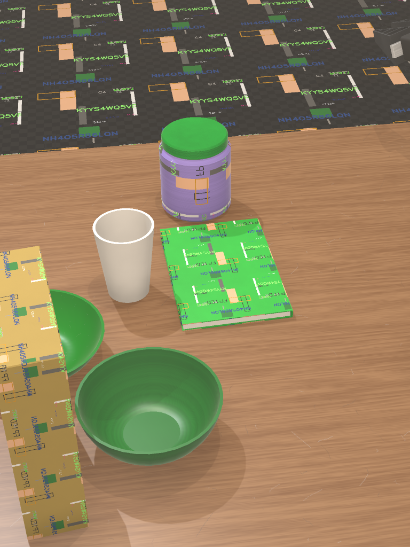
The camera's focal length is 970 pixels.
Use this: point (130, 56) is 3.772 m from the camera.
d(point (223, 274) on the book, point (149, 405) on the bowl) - 0.269 m
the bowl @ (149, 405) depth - 1.201 m
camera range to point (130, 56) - 3.772 m
